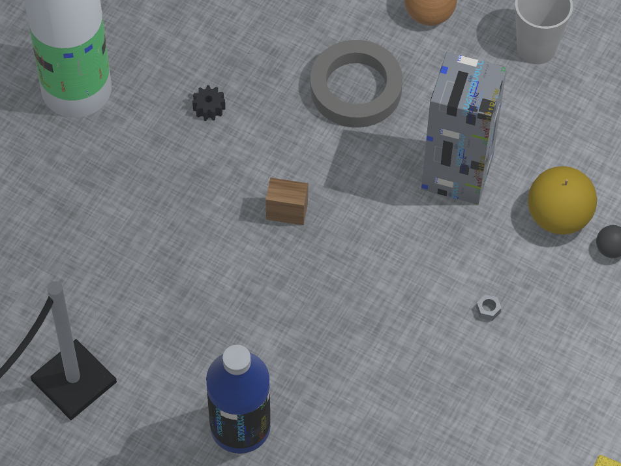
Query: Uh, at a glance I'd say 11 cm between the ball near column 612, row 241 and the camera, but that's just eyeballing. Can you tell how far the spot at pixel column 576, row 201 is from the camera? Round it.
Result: 260 cm
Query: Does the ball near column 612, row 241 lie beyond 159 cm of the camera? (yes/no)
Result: yes
